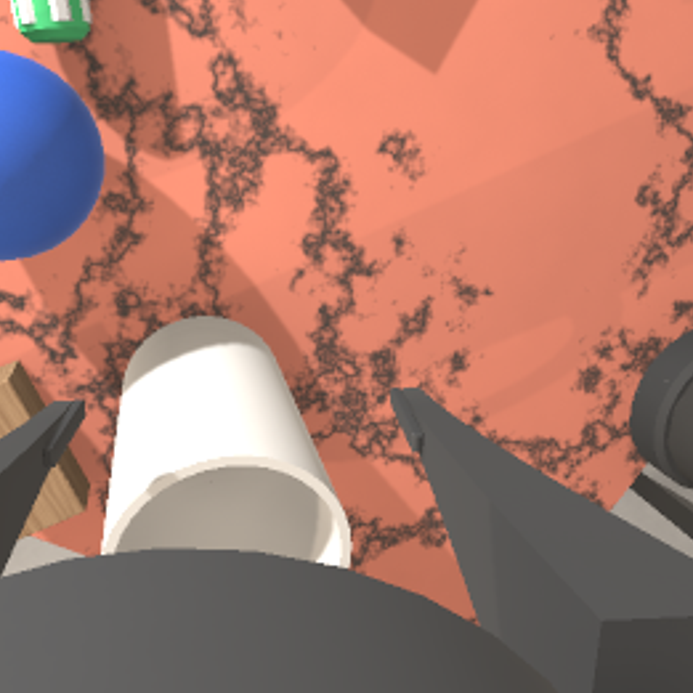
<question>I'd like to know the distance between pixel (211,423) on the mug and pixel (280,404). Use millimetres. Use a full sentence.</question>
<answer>A straight line from pixel (211,423) on the mug to pixel (280,404) would be 32 millimeters long.</answer>
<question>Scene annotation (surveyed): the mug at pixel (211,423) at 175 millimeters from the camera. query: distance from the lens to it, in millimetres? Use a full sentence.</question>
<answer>The depth of the mug at pixel (211,423) is 175 millimeters.</answer>
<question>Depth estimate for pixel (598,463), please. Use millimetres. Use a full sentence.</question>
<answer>The distance from the camera to pixel (598,463) is 354 millimeters.</answer>
